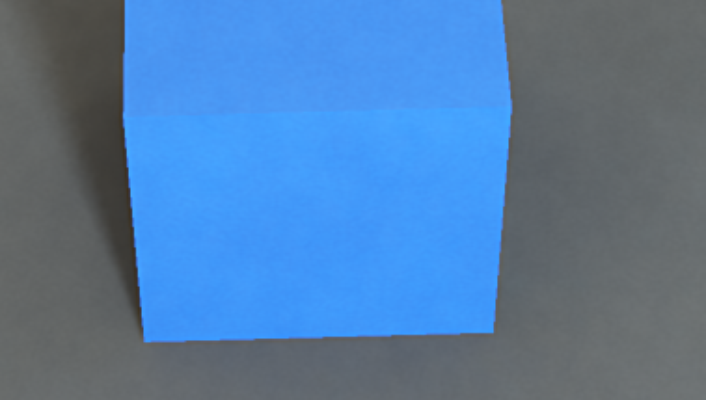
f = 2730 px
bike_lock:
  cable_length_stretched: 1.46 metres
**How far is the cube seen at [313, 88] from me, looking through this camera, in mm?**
About 310 mm.

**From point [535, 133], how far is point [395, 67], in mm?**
About 55 mm.

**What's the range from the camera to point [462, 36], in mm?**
About 315 mm.

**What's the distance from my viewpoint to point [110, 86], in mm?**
About 368 mm.

